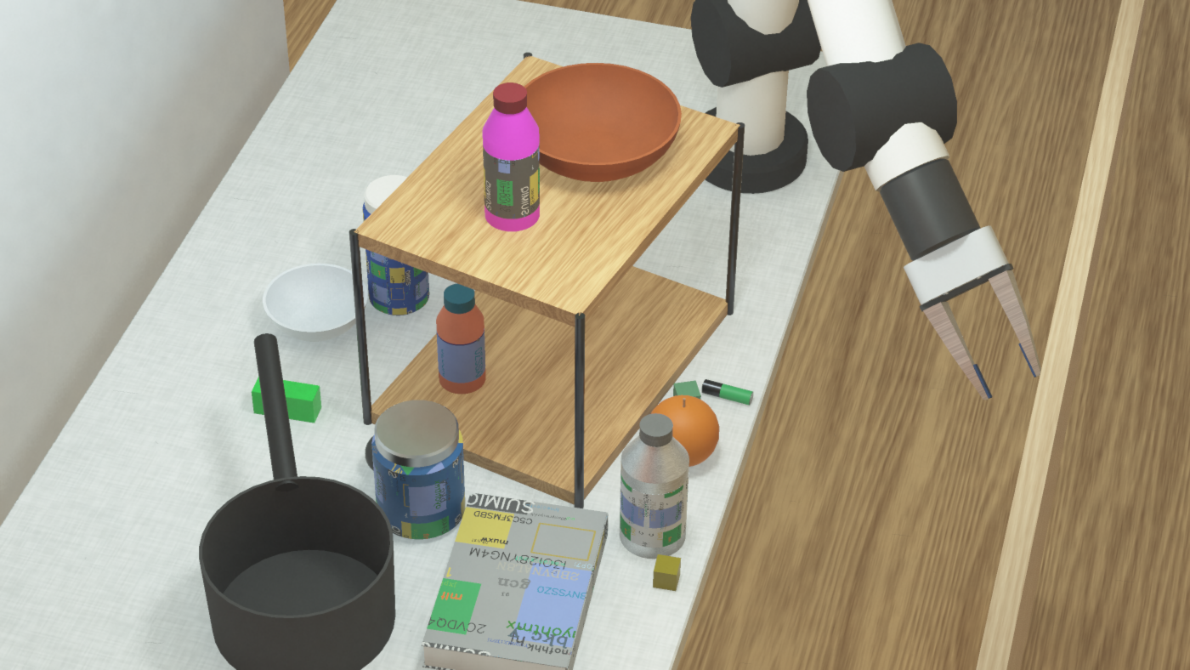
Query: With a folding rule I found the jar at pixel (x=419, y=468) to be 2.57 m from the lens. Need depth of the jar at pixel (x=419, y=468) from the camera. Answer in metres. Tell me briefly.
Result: According to the information above, 2.57 m.
